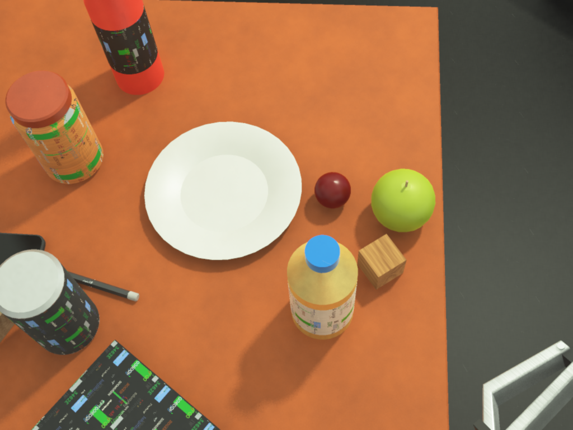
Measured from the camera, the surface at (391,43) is 89 centimeters away.
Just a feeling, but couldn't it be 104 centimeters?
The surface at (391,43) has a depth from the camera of 89 centimeters.
